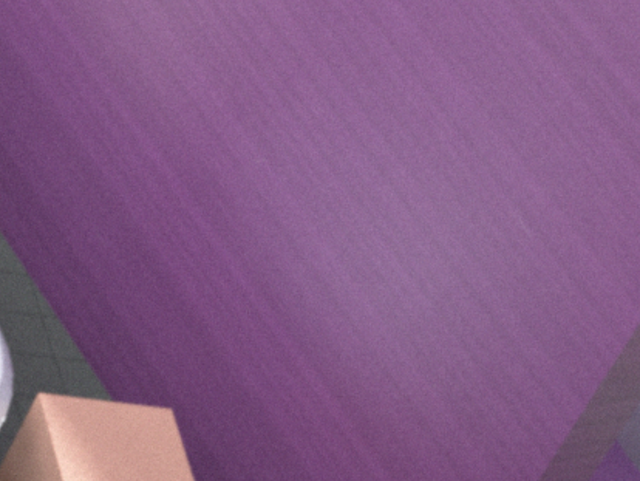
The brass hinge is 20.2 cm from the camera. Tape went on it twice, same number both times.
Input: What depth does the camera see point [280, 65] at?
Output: 85.1 cm
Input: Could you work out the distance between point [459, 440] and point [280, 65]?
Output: 9.9 cm
